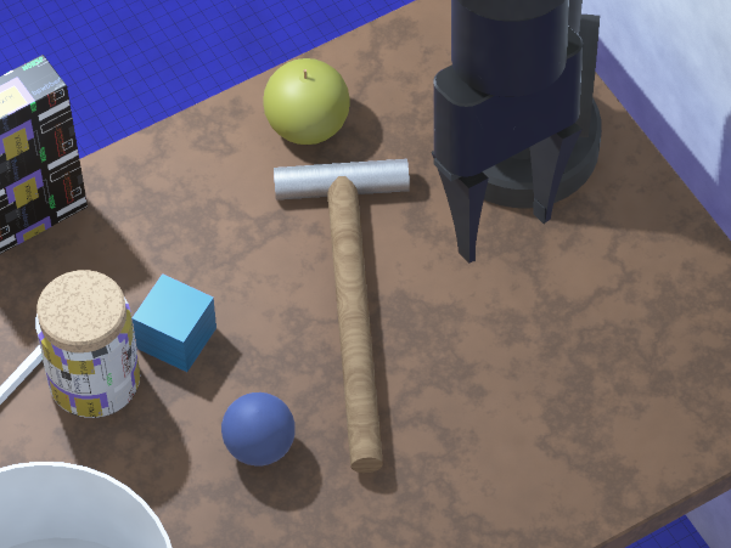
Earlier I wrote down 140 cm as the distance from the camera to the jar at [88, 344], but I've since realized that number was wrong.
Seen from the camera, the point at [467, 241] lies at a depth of 170 cm.
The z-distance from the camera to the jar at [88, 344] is 194 cm.
